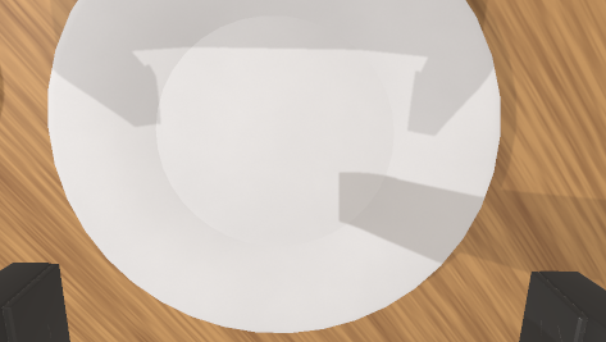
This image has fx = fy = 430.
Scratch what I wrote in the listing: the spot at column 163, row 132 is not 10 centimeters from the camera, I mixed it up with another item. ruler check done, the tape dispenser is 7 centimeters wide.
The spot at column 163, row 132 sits 20 centimeters from the camera.
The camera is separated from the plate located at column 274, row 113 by 20 centimeters.
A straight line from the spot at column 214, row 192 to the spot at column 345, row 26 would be 10 centimeters long.
